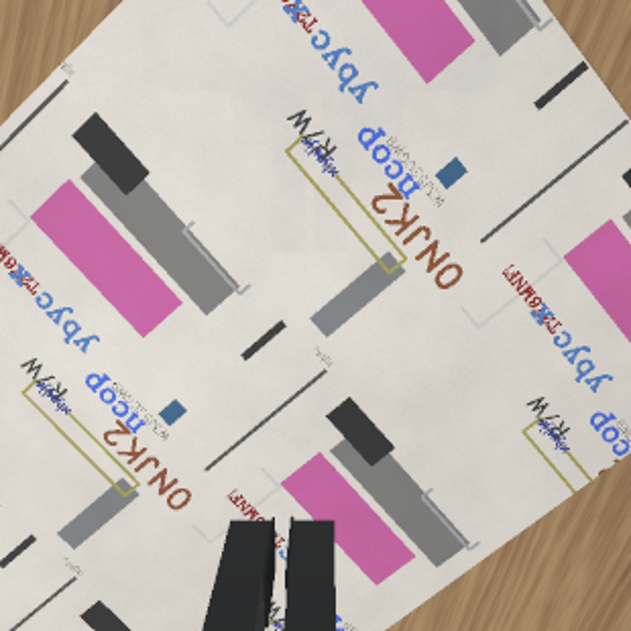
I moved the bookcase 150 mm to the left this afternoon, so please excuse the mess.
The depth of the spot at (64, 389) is 288 mm.
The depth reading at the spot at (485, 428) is 285 mm.
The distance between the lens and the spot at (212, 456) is 291 mm.
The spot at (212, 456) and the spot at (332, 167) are 103 mm apart.
